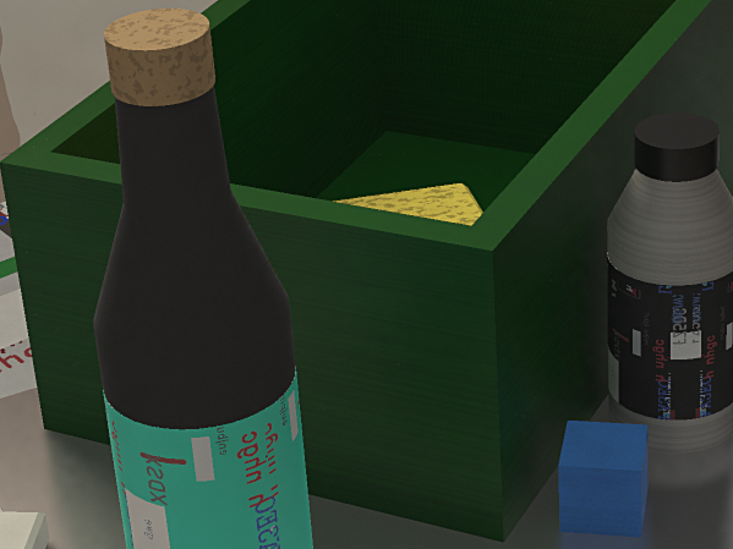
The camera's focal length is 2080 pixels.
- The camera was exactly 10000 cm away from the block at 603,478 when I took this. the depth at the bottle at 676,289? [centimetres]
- 75.6 cm.
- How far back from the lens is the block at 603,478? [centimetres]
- It looks closer to 73.8 cm, so I'd double-check that 10000 cm.
